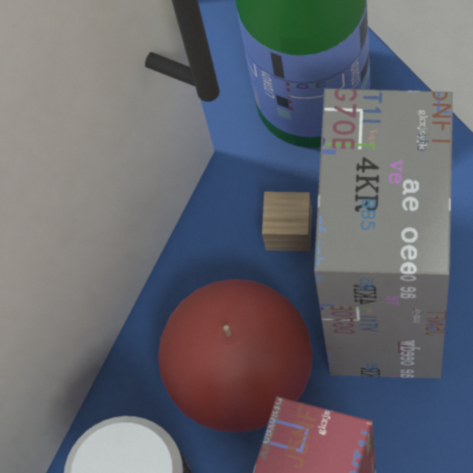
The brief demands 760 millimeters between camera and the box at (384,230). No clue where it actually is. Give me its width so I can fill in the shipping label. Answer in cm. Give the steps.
Distance ≈ 68.5 cm
Edge pixels: (316, 231), (449, 235)
Span in pixels = √((449 − 316)² + (235 − 231)²) = 133 px
Focal length ≈ 1520 px
Physical span = distance × span in pixels / focal length = 68.5 × 133 / 1520 = 6.0 cm
